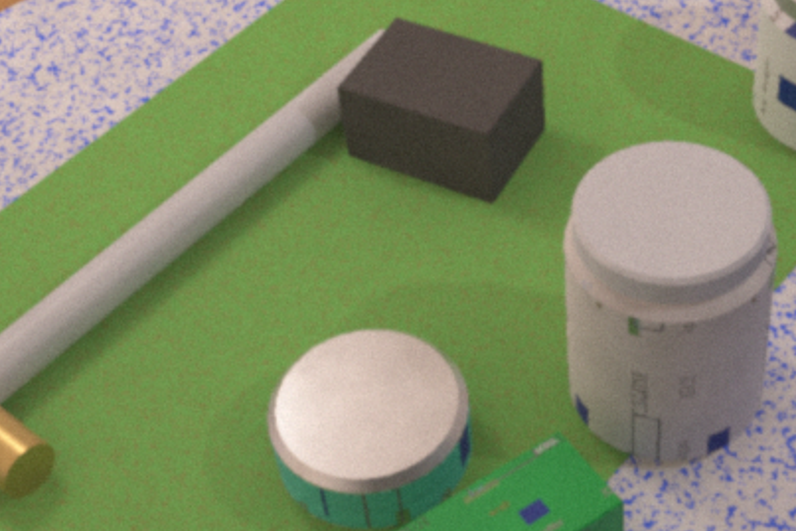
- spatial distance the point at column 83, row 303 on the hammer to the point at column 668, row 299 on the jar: 286mm.
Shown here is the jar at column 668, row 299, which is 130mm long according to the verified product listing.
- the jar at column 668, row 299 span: 130mm.
